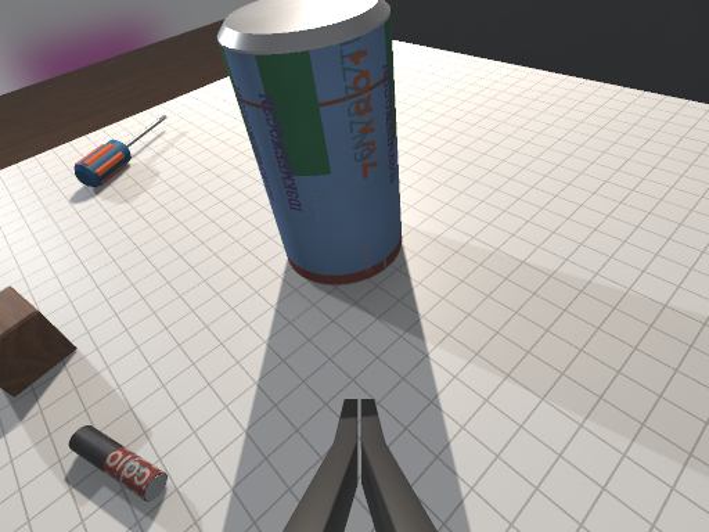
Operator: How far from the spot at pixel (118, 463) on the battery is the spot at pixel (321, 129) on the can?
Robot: About 0.146m.
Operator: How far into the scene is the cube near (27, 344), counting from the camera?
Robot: Depth: 0.19m.
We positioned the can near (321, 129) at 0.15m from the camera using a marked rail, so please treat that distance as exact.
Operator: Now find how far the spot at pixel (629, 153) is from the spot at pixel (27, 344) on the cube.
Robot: Straight line: 0.347m.
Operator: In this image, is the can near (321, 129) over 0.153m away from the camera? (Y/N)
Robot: N.
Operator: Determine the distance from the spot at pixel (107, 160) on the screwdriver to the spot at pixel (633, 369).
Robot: I get 0.35m.
